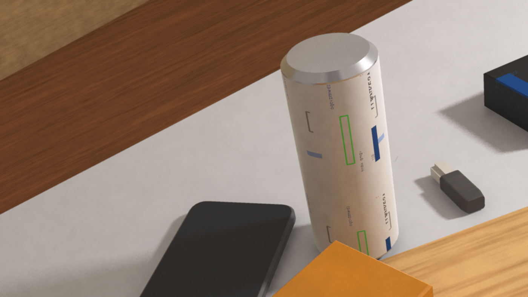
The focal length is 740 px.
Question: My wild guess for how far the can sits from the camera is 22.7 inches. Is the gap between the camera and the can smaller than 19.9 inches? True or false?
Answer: True

